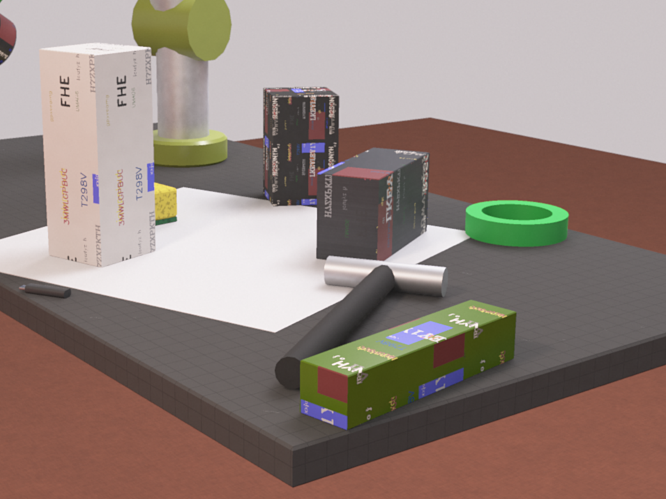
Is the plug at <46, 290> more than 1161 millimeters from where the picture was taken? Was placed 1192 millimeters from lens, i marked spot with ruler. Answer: yep
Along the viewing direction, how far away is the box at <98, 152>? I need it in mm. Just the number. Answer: 1259
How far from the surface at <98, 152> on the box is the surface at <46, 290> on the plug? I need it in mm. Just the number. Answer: 158
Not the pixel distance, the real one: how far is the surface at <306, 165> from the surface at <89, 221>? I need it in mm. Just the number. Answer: 363
